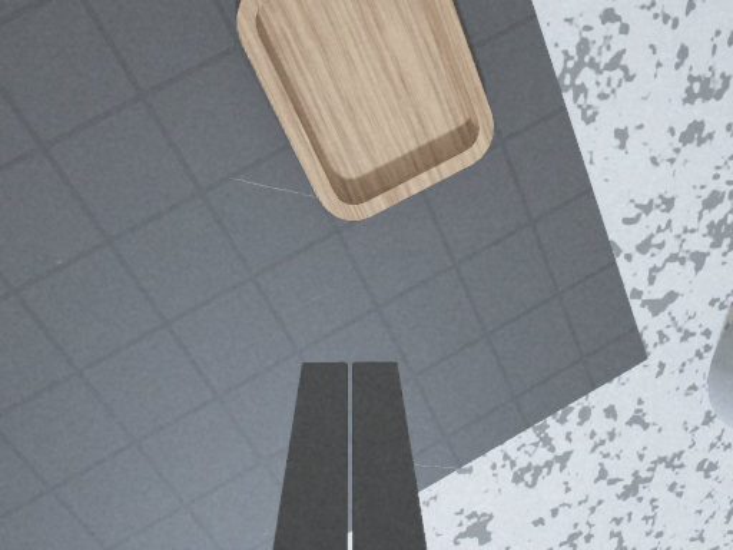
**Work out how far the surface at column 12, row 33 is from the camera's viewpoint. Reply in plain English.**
Roughly 18.9cm from the viewpoint.

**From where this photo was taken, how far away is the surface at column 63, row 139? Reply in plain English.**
Somewhere near 20.1cm.

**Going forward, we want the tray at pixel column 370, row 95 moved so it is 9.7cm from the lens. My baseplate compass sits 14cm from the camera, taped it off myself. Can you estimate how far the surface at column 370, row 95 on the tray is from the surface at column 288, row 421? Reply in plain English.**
My estimate is 14.3cm.

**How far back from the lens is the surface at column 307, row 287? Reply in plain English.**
Approximately 23.8cm.

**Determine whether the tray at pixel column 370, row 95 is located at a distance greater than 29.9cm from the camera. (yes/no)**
no

